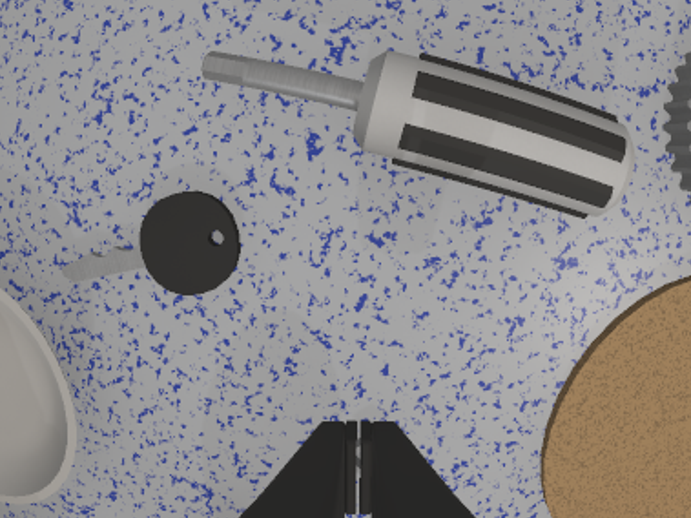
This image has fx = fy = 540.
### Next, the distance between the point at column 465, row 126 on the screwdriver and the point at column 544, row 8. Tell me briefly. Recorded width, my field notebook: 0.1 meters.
Roughly 0.048 meters.

